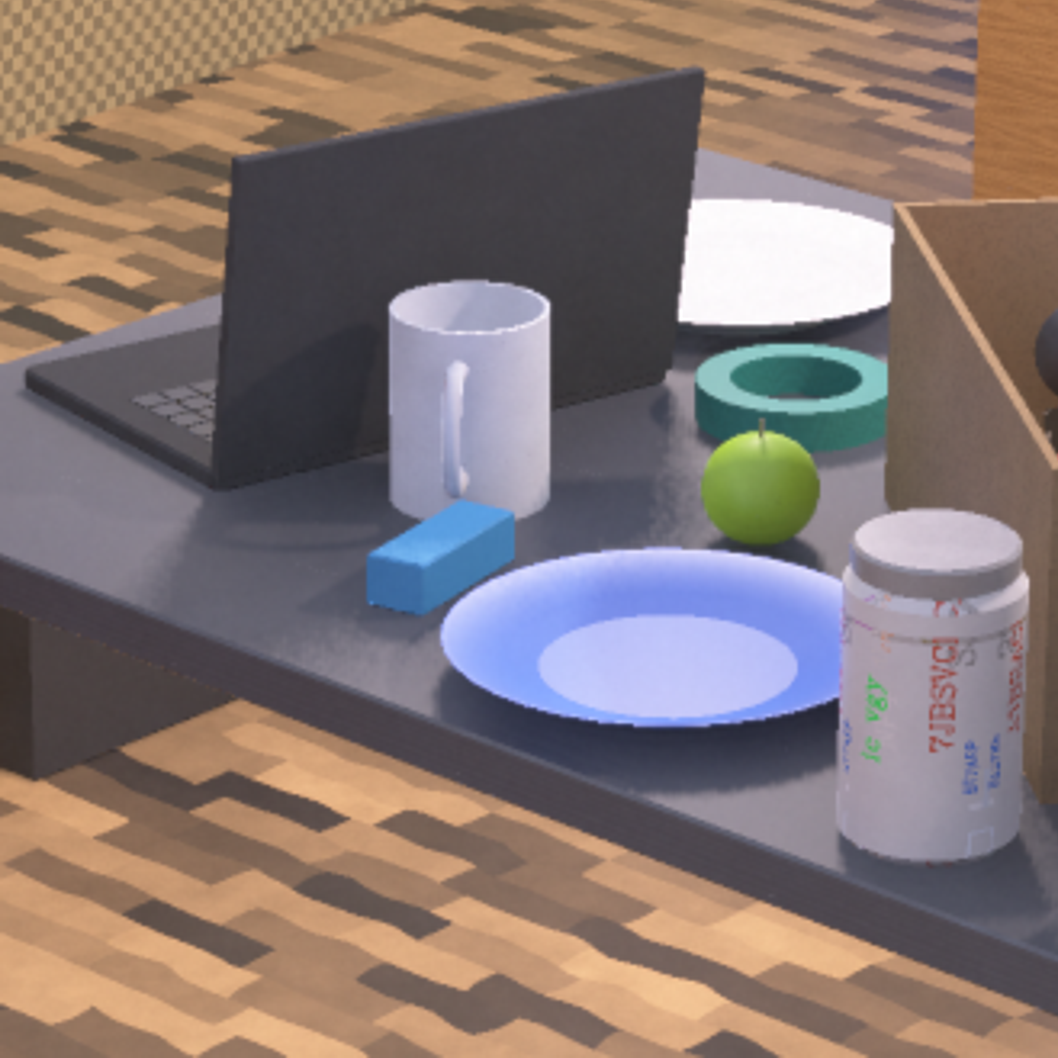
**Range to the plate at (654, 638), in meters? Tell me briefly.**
Roughly 2.49 m from the viewpoint.

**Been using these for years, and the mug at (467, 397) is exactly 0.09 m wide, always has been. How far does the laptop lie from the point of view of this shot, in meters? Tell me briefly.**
2.87 m from the camera.

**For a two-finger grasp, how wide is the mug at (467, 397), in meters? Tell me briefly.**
0.09 m wide.

